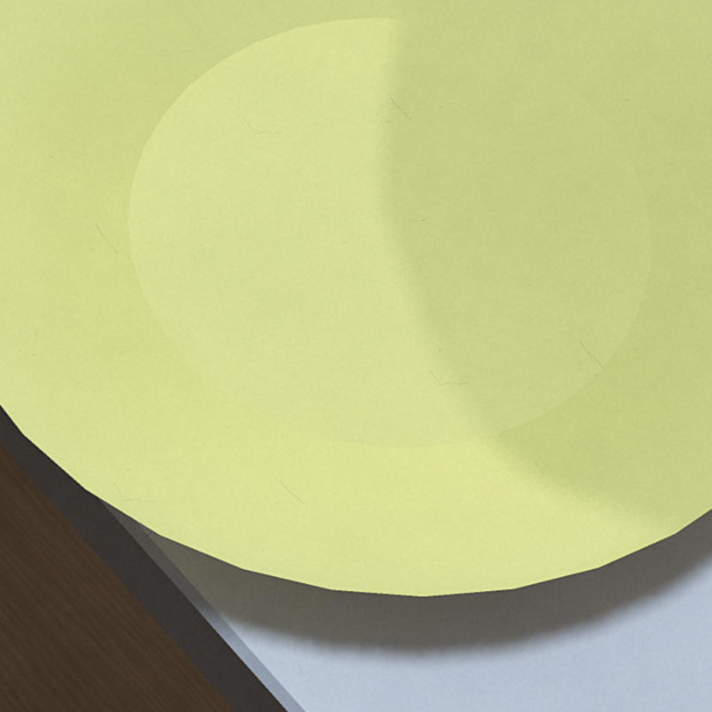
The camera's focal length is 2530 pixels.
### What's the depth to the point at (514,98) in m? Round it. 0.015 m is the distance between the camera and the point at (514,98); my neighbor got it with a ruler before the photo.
About 0.56 m, going by the photo. Is 0.015 m a typo?

